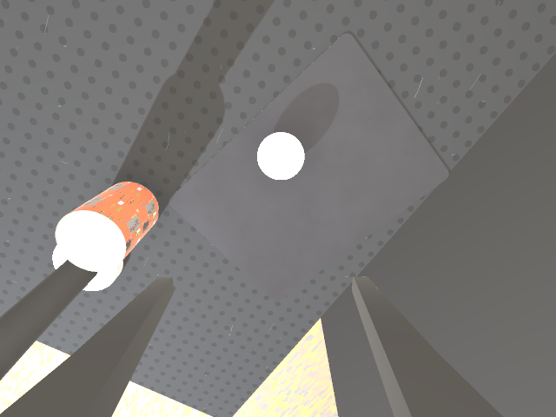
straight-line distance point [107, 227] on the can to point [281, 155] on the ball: 19.8 centimetres
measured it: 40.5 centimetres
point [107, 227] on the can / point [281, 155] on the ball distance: 40.5 centimetres
